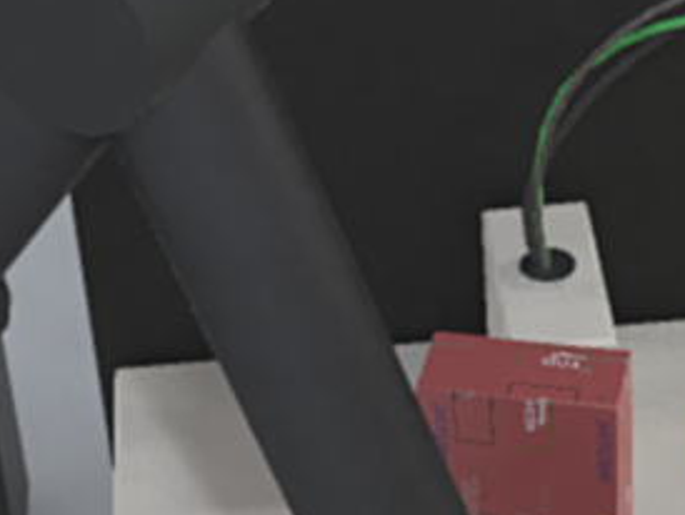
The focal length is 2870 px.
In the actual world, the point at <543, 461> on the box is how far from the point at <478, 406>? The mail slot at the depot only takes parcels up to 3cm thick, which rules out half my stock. about 4cm
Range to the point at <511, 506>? about 122cm
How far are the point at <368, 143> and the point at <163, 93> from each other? about 44cm
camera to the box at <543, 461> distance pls about 120cm
